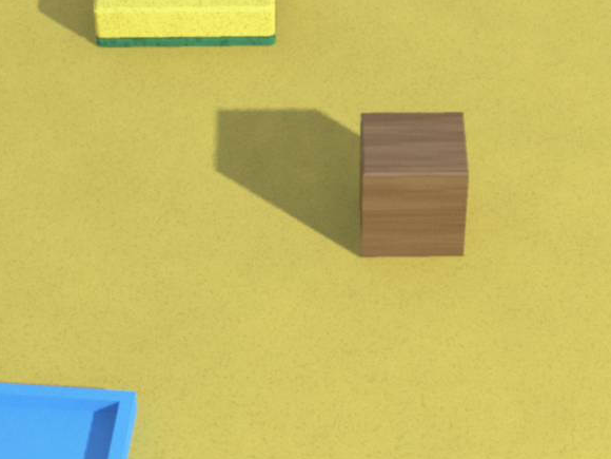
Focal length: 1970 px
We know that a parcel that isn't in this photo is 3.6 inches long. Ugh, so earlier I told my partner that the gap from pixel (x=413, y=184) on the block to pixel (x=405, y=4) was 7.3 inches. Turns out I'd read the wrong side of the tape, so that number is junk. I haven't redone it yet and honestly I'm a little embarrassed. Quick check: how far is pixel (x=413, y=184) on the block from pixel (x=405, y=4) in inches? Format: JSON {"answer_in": 8.2}
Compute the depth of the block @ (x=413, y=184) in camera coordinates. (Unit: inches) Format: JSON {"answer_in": 37.1}
